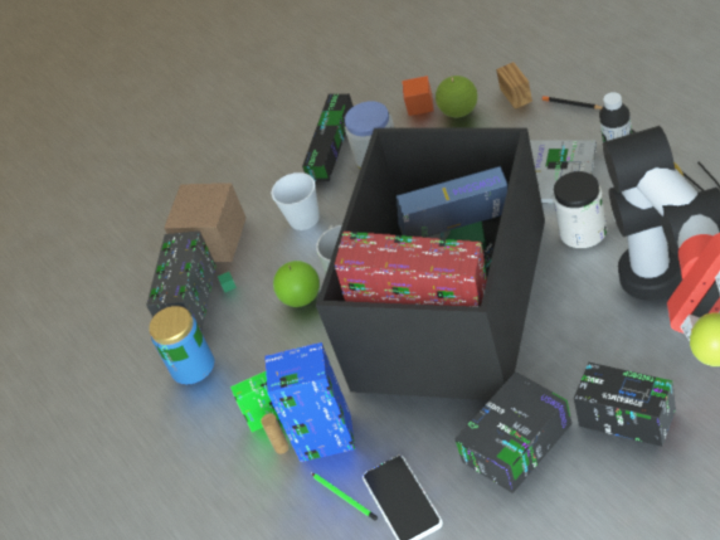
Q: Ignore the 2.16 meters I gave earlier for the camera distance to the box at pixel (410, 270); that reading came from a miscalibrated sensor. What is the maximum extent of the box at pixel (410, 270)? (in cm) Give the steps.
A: Depth: about 194.4 cm
Endpoints: (335, 266), (484, 272)
Size in the image = sqrt((484 - 335)^2 + (272 - 266)^2) = 149 px
Focal length: about 1350 px
True size = depth * size in the image / focal length = 194.4 * 149 / 1350 = 21.5 cm
